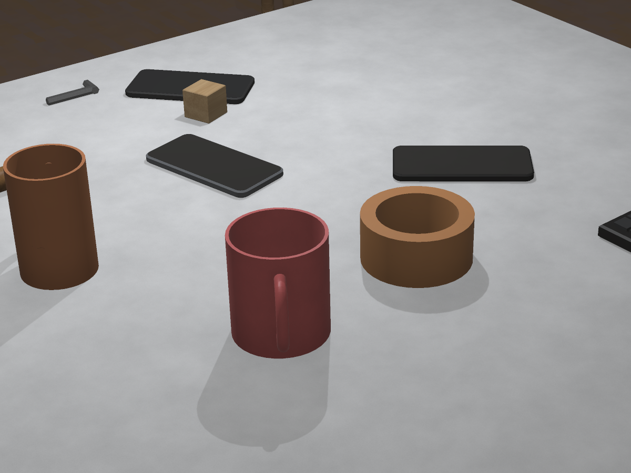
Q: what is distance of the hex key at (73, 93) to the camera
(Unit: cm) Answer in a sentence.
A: The camera is 156.3 cm from the hex key at (73, 93).
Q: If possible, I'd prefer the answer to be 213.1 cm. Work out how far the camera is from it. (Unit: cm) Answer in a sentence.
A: It's roughly 156.3 cm from the lens.
